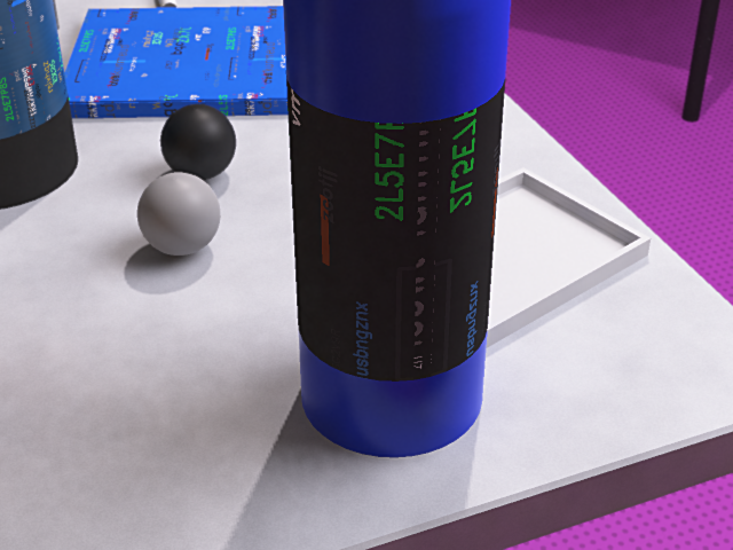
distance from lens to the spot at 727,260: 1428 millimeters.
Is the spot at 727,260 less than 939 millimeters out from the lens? no
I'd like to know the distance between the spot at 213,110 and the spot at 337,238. approx. 197 millimeters
